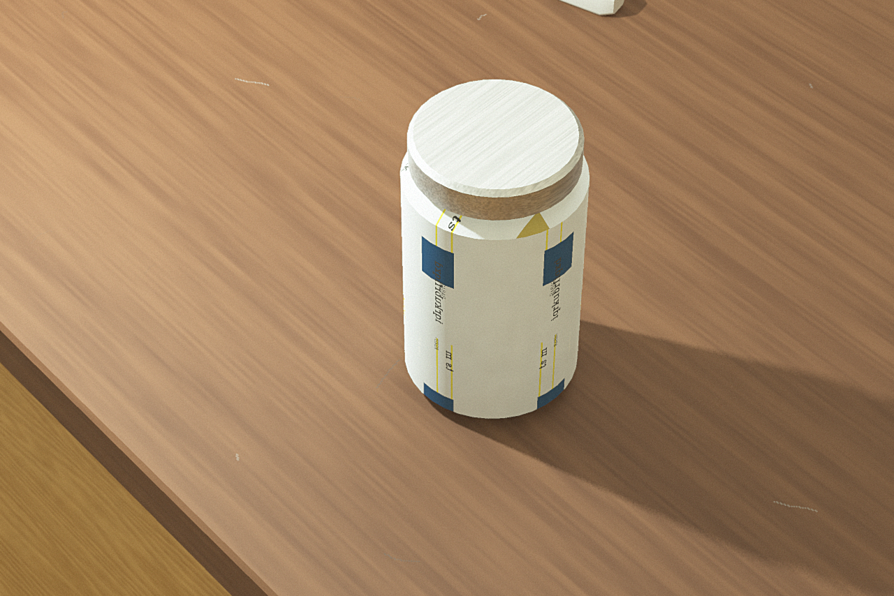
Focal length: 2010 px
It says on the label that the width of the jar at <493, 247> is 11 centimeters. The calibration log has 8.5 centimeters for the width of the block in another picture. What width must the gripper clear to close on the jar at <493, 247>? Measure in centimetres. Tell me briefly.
Using the given value, 11cm.

